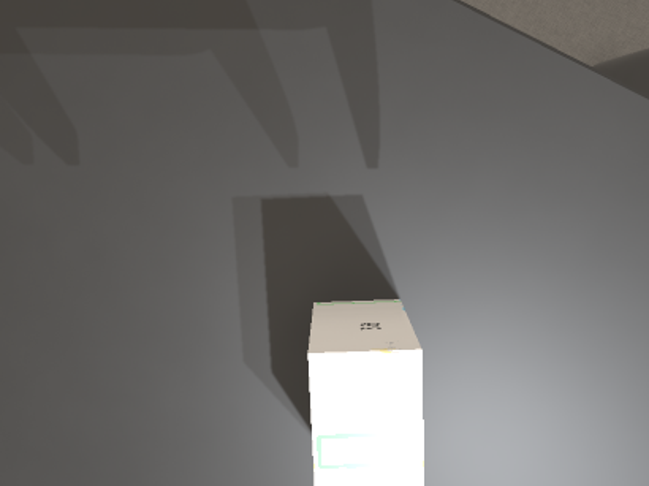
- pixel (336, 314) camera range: 11 inches.
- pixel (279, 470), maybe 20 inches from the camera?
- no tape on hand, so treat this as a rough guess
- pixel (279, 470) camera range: 13 inches.
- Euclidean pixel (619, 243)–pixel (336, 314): 5 inches.
